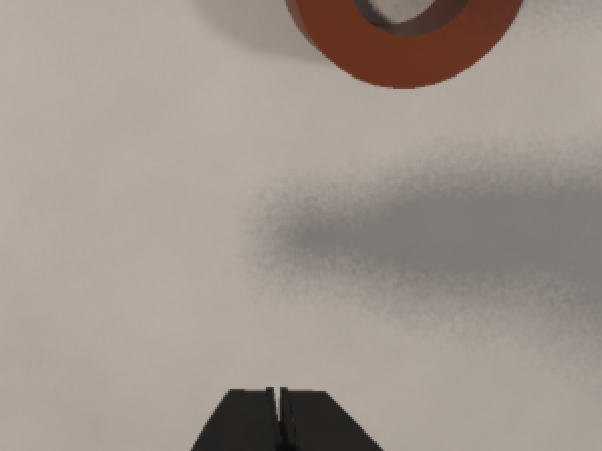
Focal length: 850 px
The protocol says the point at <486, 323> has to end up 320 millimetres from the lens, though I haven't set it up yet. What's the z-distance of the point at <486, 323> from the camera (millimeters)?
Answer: 264 mm.
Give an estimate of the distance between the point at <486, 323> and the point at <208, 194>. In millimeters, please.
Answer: 95 mm.
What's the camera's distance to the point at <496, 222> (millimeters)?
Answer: 252 mm.
